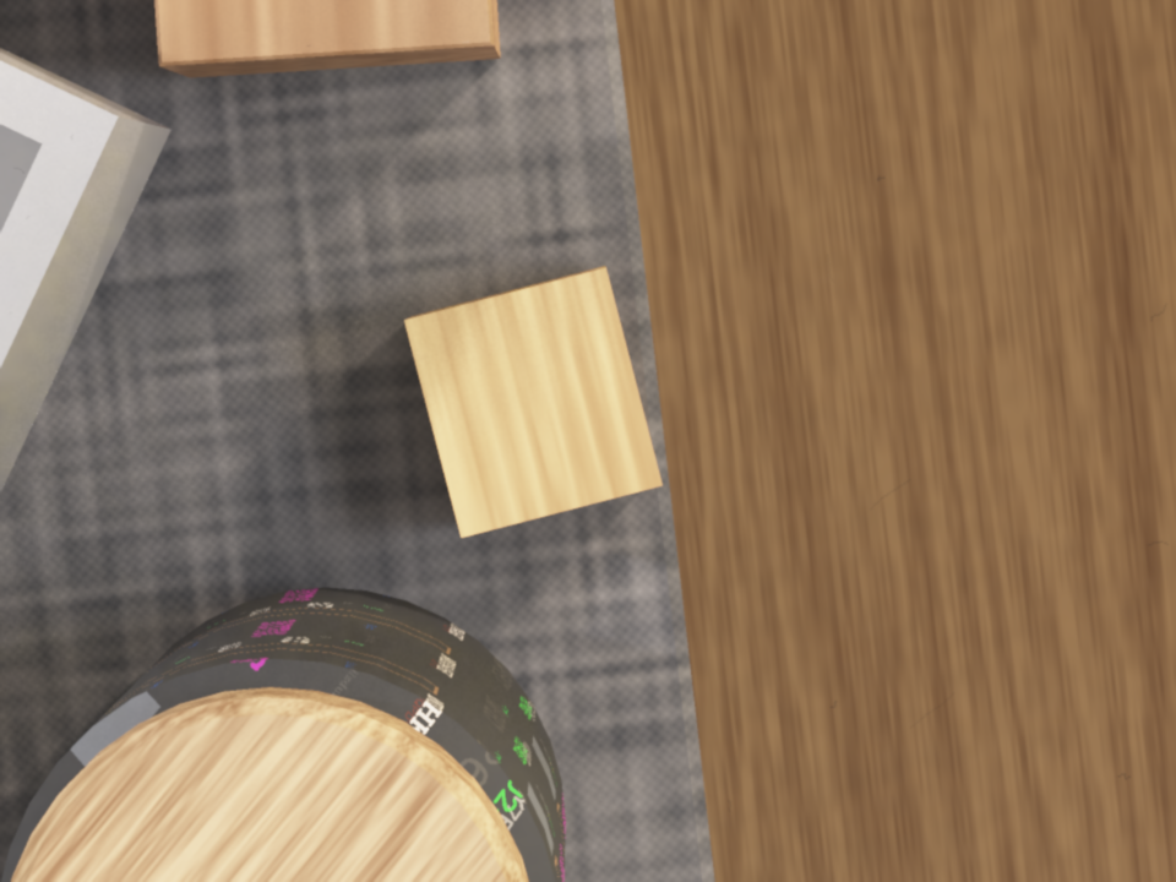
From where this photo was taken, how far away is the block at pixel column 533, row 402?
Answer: Along the camera's viewing axis, the block at pixel column 533, row 402 is 63 centimetres out.
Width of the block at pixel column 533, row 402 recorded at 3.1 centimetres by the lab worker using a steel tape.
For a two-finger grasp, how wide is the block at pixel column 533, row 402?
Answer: Edge to edge, the block at pixel column 533, row 402 spans 3.1 centimetres.
